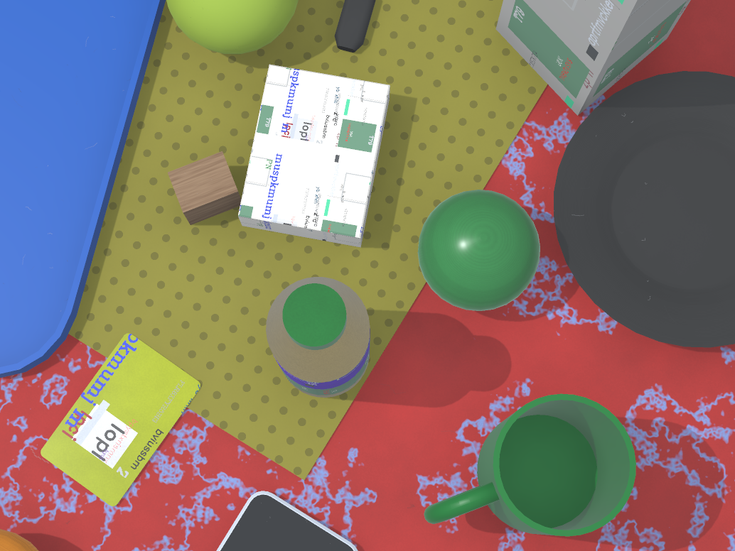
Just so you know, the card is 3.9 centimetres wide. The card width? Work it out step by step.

Real size = 3.9 cm, as given
Answer: 3.9 cm
